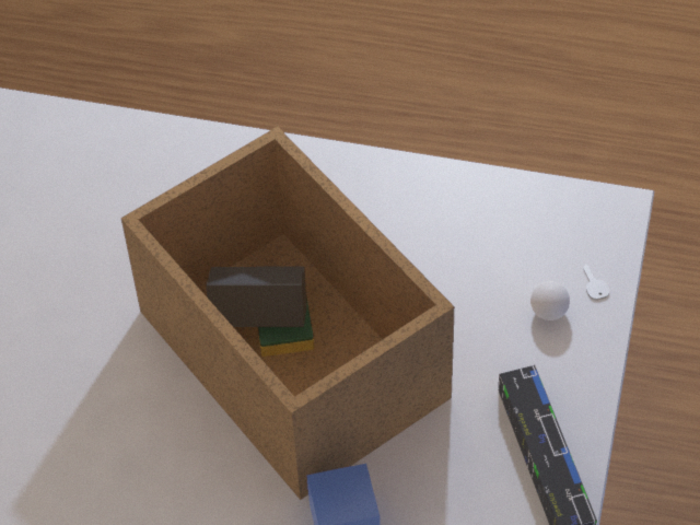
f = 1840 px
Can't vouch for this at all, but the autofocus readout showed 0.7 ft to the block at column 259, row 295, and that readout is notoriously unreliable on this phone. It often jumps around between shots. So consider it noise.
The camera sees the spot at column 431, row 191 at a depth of 7 ft.
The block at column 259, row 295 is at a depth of 6.4 ft.
